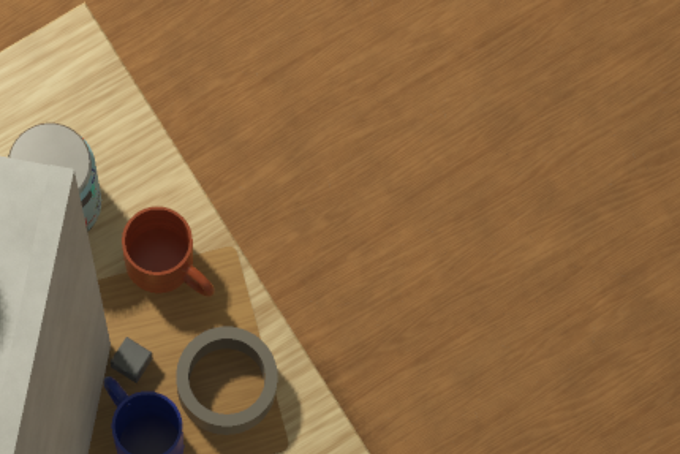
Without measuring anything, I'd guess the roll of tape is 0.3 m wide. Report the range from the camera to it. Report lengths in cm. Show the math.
True size ≈ 9.9 cm
Edge pixels: (176, 373), (276, 387)
Size in pixels = √((276 − 176)² + (387 − 373)²) = 101 px
Focal length ≈ 2180 px
Distance = focal length × true size ÷ size in pixels = 2180 × 9.9 ÷ 101 = 213.7 cm
